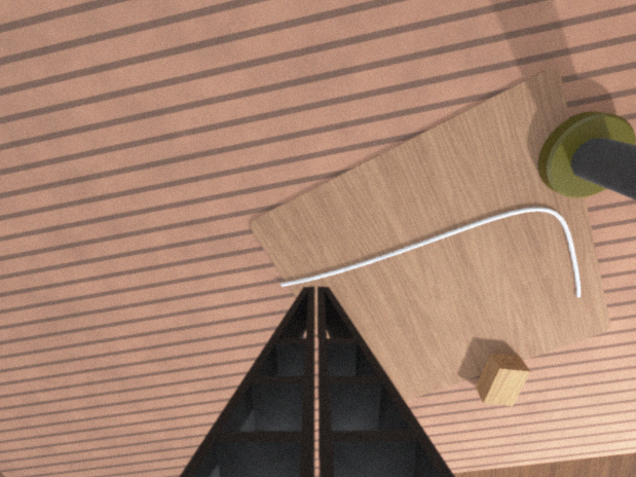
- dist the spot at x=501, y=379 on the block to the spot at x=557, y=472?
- roughly 1722 mm
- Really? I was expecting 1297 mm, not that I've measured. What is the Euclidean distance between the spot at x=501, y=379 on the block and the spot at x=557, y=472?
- roughly 1722 mm
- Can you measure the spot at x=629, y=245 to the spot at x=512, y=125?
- roughly 234 mm
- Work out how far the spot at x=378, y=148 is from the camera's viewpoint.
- roughly 387 mm
